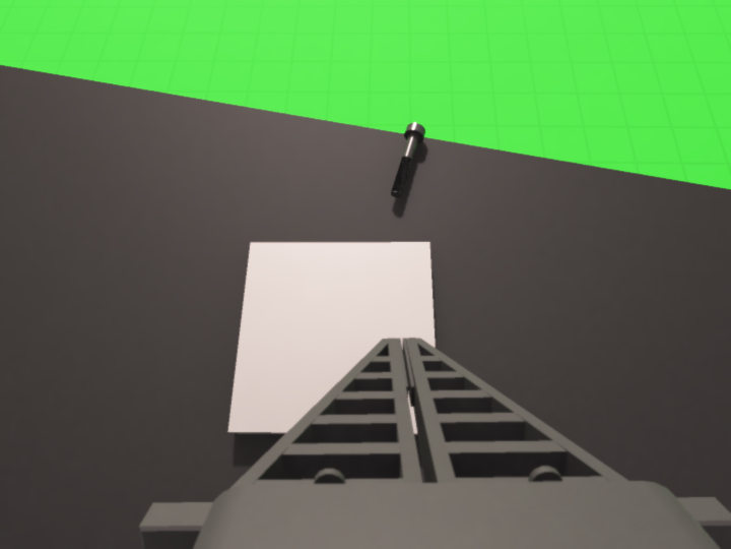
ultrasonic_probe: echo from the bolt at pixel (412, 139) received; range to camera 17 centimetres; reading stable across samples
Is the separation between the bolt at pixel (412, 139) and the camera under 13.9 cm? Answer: no
